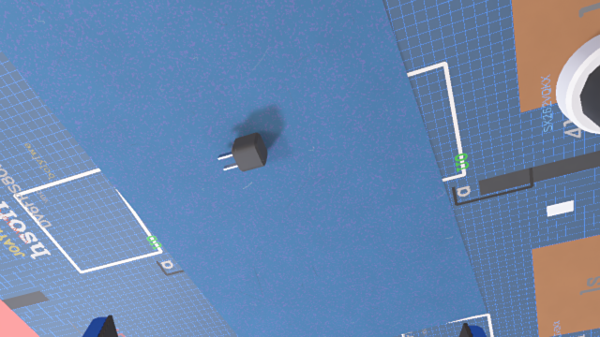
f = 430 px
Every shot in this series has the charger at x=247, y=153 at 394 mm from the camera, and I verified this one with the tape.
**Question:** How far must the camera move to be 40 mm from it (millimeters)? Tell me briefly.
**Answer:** Going by the figure you gave, it's 354 mm.

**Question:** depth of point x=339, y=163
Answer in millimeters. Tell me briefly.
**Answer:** Depth: 430 mm.

